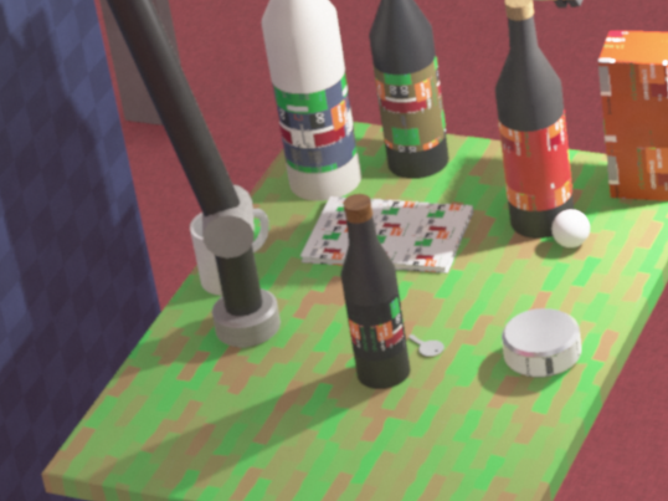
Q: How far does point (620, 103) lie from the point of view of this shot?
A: 10.2 ft
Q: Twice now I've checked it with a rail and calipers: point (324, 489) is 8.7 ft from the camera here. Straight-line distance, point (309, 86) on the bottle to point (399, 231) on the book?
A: 0.6 ft
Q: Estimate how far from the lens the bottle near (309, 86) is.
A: 9.7 ft
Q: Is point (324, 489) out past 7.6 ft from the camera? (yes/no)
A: Yes
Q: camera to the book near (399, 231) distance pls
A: 9.7 ft
